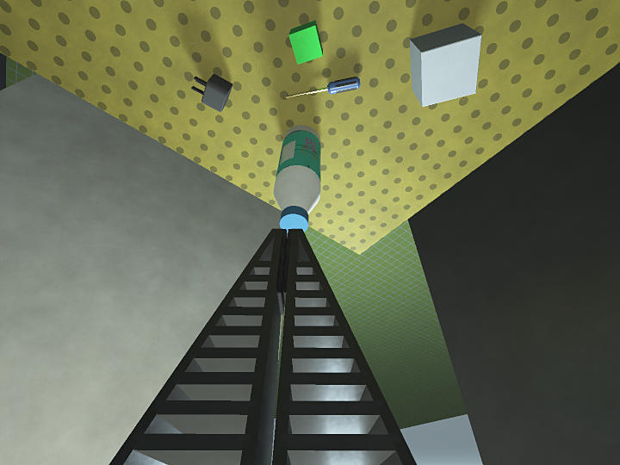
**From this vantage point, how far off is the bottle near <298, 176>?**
About 326 mm.

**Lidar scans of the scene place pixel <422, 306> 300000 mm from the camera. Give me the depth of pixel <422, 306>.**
It looks closer to 2253 mm, so I'd double-check that 300000 mm.

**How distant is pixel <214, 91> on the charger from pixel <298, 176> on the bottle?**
About 148 mm.

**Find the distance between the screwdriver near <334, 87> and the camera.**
About 364 mm.

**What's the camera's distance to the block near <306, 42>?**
About 318 mm.

